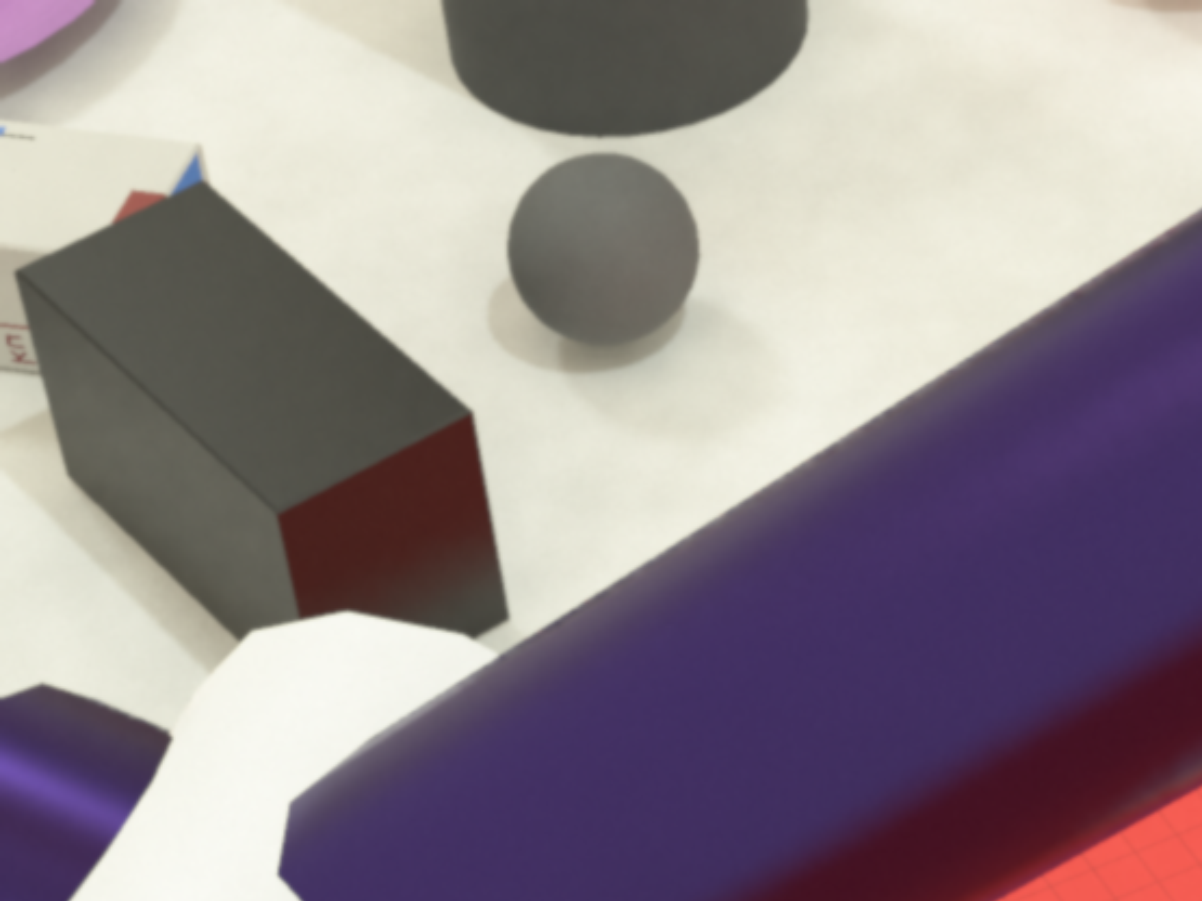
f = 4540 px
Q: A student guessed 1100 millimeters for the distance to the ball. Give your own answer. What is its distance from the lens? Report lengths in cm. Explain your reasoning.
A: Real size ~ 4.2 cm
Opposite edges: (535, 181), (670, 316)
Size in the image = sqrt((670 - 535)**2 + (316 - 181)**2) = 191 px
Distance = focal length * real size / size in the image = 4540 * 4.2 / 191 = 99.8 cm
